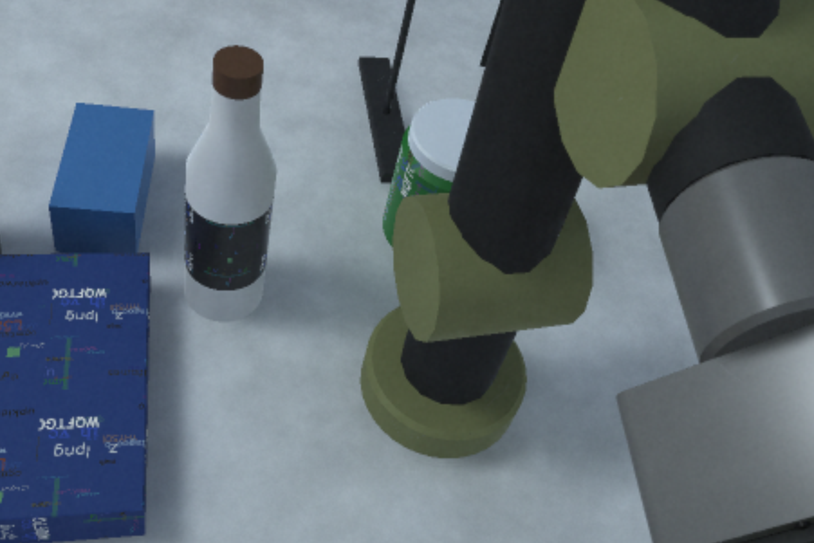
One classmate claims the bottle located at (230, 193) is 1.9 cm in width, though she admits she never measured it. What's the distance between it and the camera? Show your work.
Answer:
True span ≈ 5.7 cm
Opposite edges: (186, 181), (274, 184)
Span in pixels = √((274 − 186)² + (184 − 181)²) = 88 px
Focal length ≈ 950 px
Depth = focal length × true span / span in pixels = 950 × 5.7 / 88 = 61.5 cm
